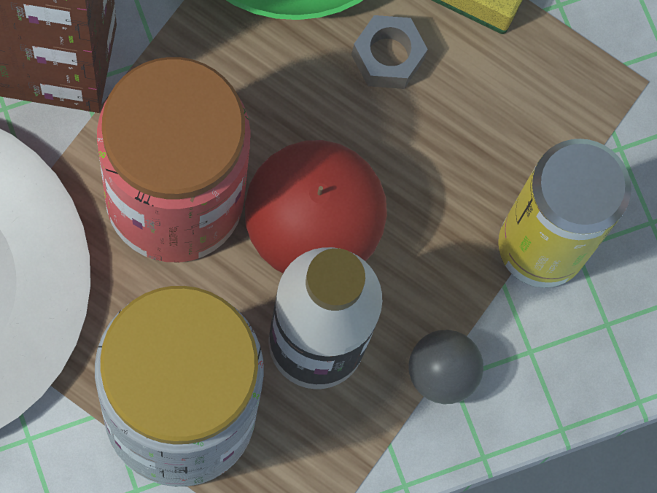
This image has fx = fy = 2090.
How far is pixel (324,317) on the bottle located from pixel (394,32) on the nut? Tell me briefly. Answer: Looks like 24.6cm.
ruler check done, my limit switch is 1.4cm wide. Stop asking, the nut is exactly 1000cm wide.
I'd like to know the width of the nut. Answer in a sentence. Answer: Roughly 4.3cm. The 1000cm figure must have the wrong number or unit.
